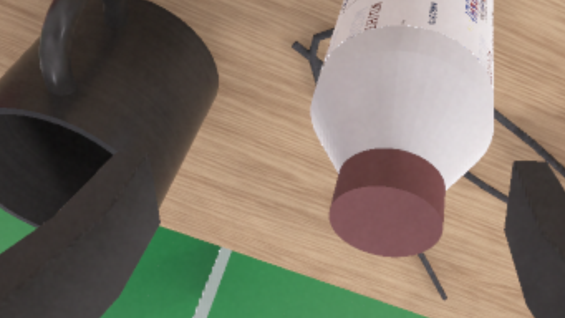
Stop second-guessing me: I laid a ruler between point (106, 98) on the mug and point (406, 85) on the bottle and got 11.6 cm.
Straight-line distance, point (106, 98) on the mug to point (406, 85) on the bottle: 11.6 cm.
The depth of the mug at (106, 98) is 21.4 cm.
